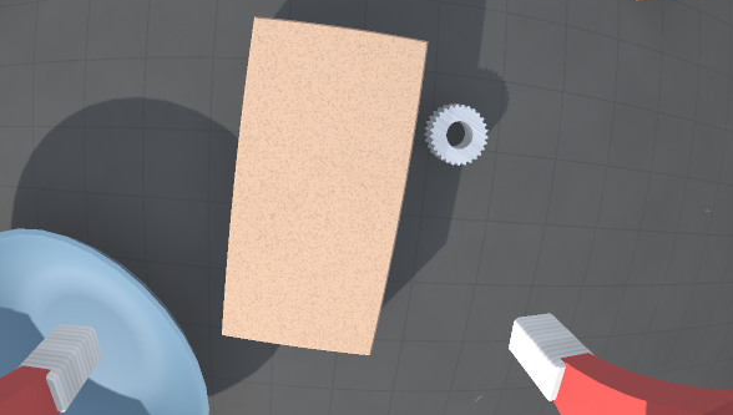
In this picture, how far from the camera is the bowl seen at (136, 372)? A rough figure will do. 0.23 metres.
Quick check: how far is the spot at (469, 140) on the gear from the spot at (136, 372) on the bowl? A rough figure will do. 0.23 metres.
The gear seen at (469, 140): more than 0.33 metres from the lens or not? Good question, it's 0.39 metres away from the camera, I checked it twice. Yes.
